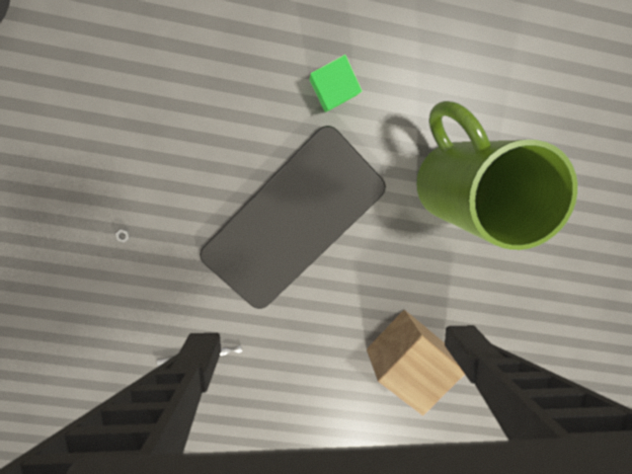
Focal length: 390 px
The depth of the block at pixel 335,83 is 285mm.
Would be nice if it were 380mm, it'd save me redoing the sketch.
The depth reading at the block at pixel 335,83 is 285mm.
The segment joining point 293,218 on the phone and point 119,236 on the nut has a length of 146mm.
